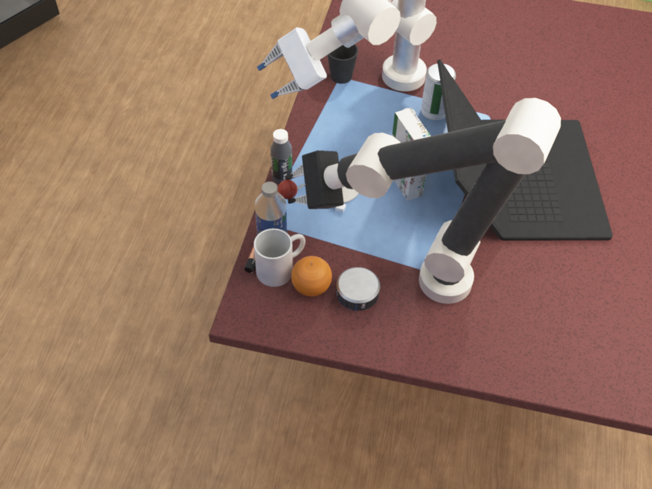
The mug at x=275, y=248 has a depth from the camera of 163 centimetres.
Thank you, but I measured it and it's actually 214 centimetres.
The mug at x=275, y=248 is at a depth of 214 centimetres.
